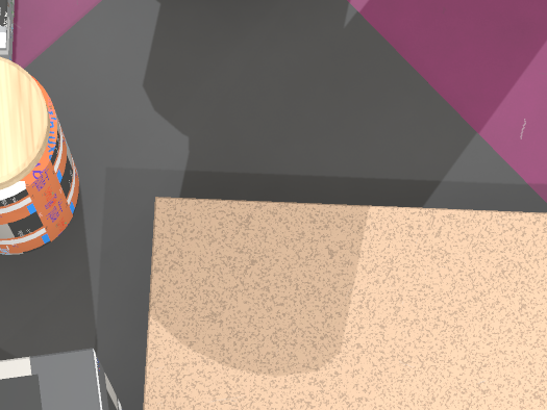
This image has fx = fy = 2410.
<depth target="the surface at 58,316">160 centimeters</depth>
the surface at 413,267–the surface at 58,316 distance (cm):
24
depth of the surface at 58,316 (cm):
160
